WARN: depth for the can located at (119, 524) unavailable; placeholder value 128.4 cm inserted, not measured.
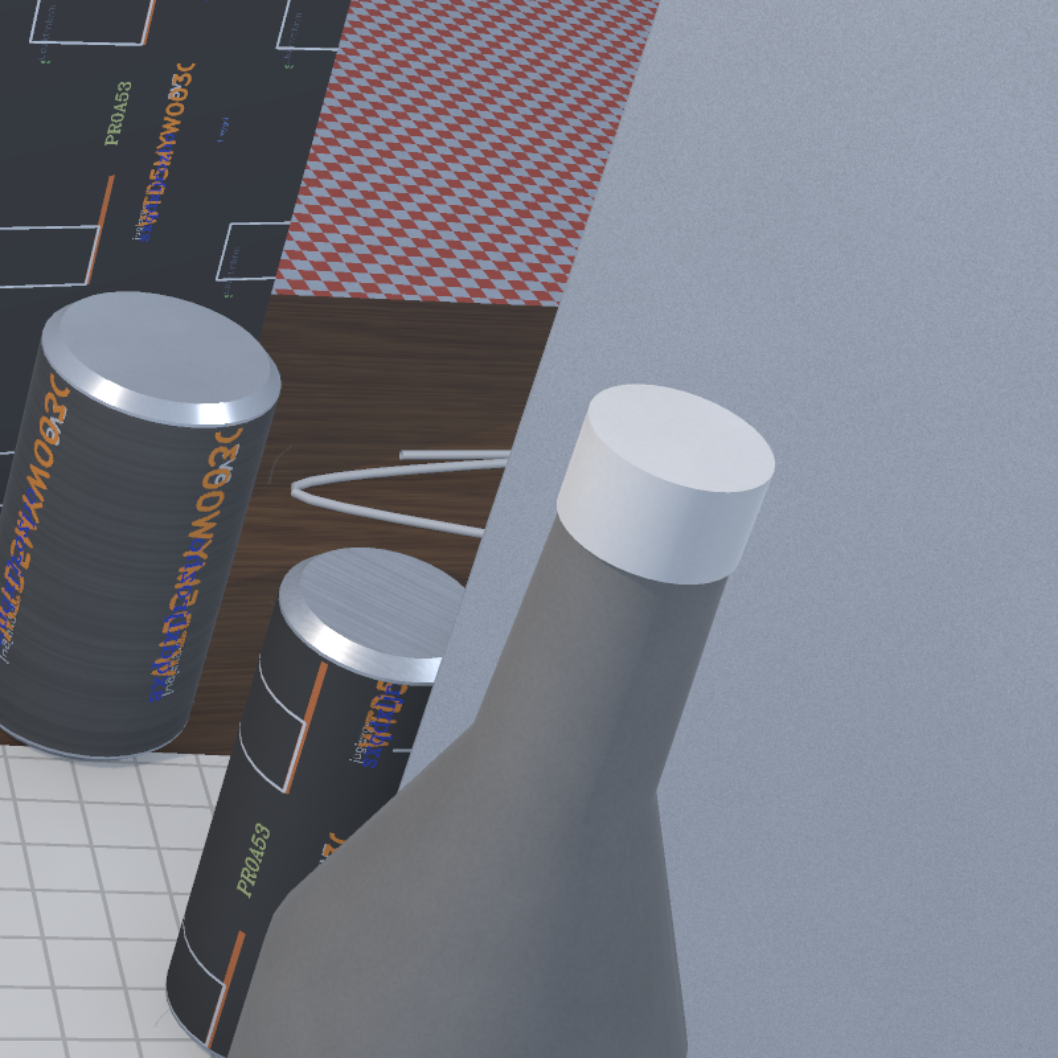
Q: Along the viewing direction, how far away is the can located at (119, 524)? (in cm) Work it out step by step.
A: Physical size ~ 6.4 cm
Opposite edges: (4, 498), (233, 556)
Size in pixels = sqrt((233 - 4)**2 + (556 - 498)**2) = 236 px
Focal length ~ 2820 px
Distance = focal length * physical size / size in pixels = 2820 * 6.4 / 236 = 76.5 cm
